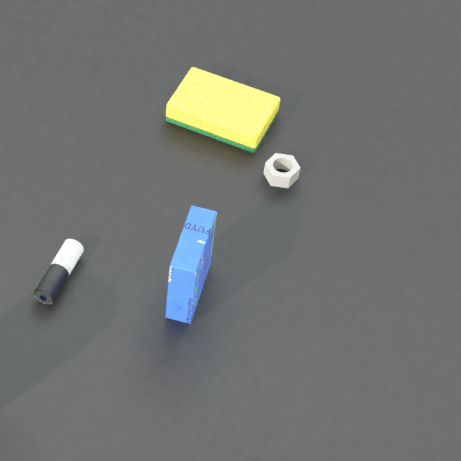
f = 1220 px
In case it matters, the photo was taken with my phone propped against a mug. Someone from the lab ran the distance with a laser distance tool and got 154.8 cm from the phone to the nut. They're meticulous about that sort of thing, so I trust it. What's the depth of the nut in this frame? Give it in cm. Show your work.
Depth = 154.8 cm (as stated)
Answer: 154.8 cm
